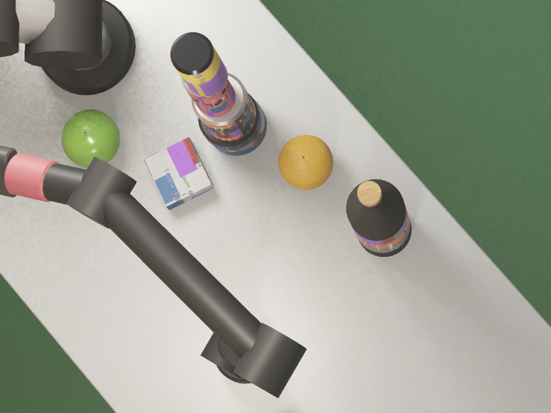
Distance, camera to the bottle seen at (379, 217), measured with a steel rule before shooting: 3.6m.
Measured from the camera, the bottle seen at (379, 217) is 3.6m away.
